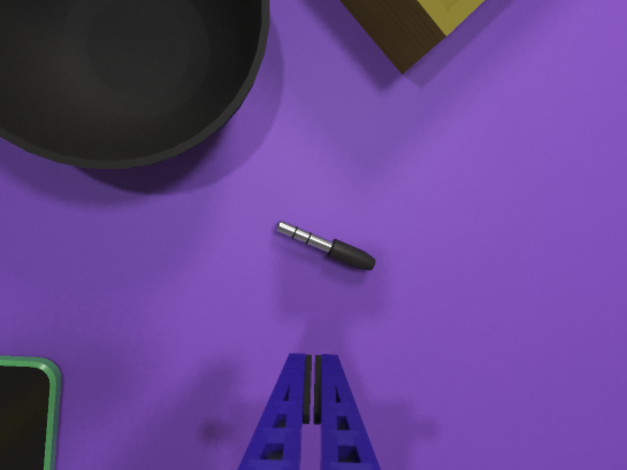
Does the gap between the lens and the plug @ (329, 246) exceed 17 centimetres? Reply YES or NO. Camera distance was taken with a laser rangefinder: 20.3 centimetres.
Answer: YES
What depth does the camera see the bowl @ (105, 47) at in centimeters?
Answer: 18.4 centimetres
